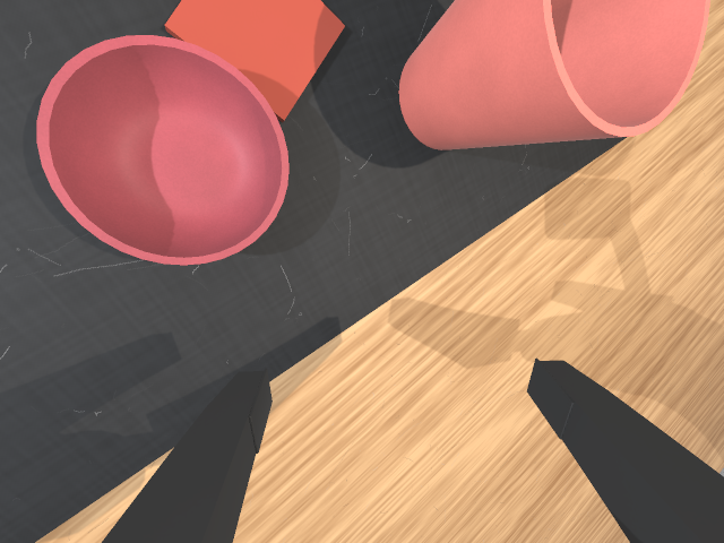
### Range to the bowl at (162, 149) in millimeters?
135

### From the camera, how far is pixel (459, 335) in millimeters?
223

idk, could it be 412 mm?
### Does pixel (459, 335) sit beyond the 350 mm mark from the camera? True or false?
false

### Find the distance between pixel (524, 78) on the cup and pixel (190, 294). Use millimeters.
160

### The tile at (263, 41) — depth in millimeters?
143

